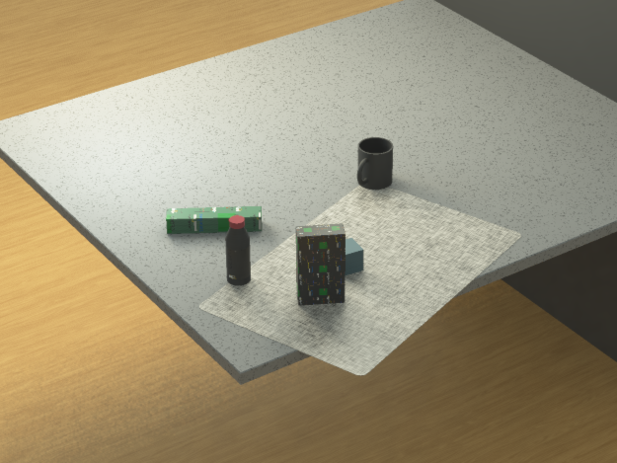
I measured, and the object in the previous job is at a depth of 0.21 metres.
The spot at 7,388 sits 4.25 metres from the camera.
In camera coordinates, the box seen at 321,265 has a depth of 3.27 metres.
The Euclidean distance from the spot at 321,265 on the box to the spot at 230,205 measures 0.43 metres.
